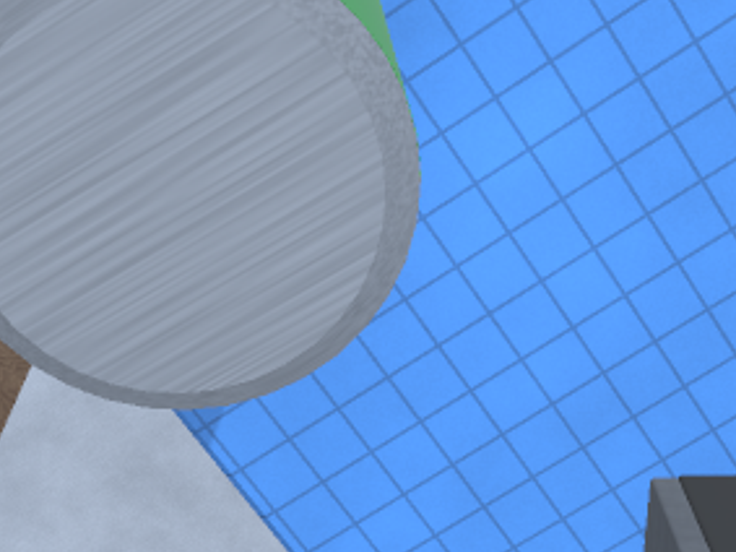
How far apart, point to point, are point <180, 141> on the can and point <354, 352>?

approx. 159mm

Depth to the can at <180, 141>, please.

approx. 144mm

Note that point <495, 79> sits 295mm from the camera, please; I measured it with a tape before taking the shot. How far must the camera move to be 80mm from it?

215mm

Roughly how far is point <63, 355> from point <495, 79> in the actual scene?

approx. 156mm

